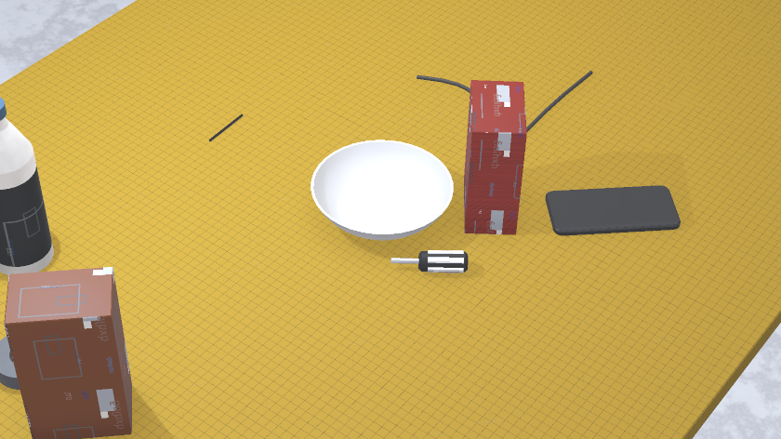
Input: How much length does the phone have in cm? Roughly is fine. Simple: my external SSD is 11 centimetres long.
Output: 15 centimetres
